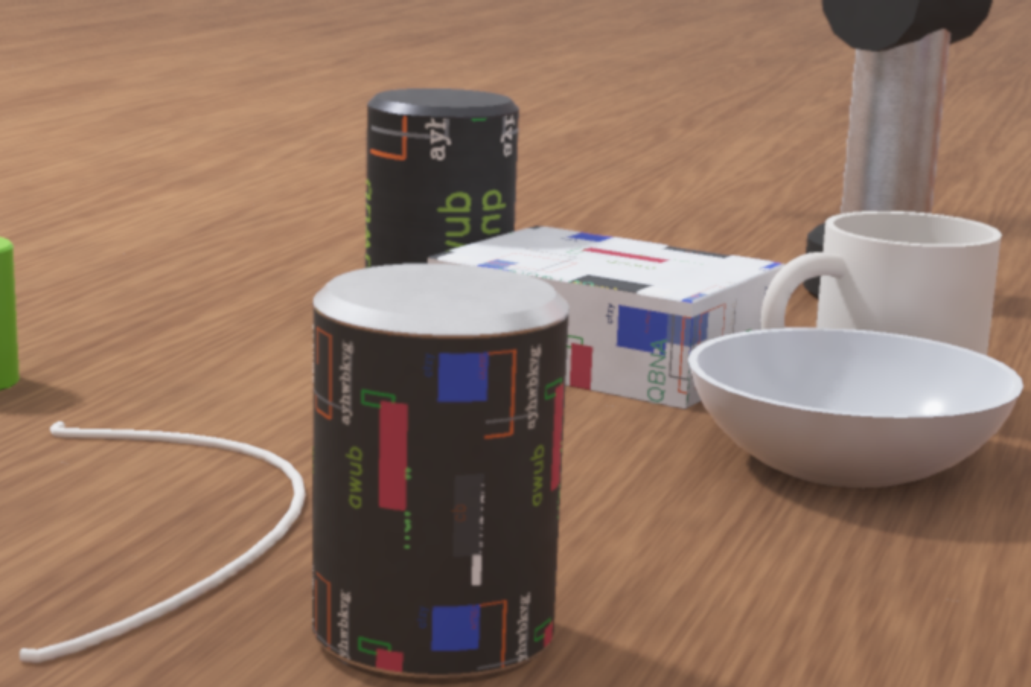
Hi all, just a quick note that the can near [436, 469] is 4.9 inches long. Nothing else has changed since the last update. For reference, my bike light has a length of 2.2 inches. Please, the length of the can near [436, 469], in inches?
4.9

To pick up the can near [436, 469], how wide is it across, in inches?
2.8

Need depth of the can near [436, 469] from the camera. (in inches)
21.3

